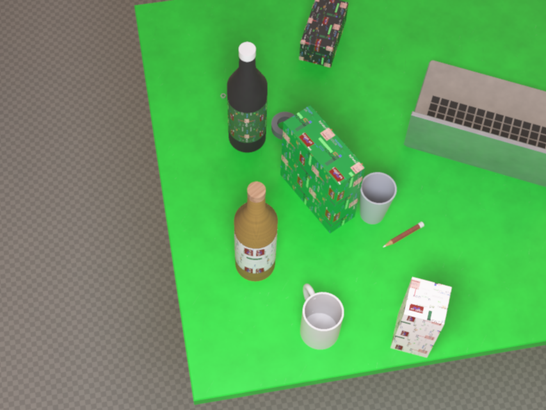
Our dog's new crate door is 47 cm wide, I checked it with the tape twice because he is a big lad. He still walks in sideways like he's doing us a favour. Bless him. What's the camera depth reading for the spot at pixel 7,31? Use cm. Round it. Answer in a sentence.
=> The distance from the camera to the spot at pixel 7,31 is 321 cm.
